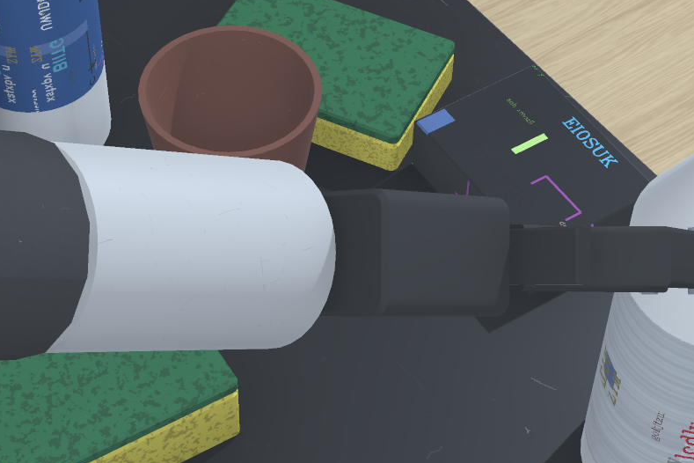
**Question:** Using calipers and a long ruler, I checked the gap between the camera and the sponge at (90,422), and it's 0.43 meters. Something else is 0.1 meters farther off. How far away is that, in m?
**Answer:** 0.53

